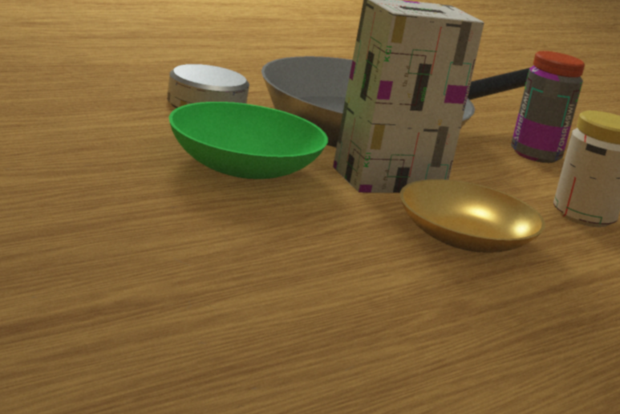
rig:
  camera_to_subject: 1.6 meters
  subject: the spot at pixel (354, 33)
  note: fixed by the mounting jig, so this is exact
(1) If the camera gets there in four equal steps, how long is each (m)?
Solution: 0.4 meters.
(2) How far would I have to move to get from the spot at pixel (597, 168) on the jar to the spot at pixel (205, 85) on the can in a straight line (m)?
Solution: About 0.417 meters.
